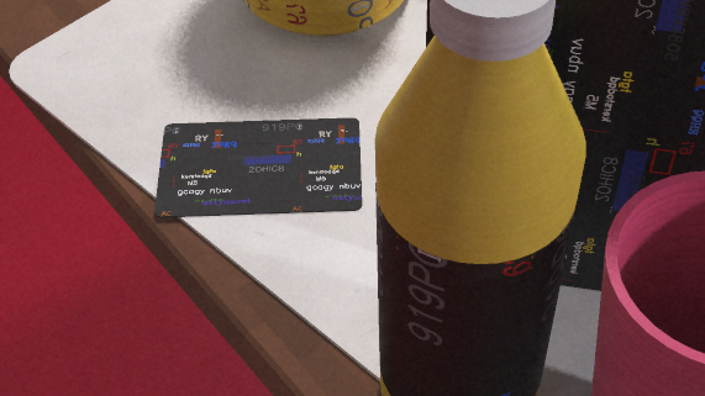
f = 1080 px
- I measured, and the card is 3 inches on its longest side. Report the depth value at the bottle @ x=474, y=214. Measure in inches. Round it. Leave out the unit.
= 10
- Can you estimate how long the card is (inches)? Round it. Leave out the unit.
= 3
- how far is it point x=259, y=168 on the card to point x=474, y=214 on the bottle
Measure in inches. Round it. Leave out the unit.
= 7
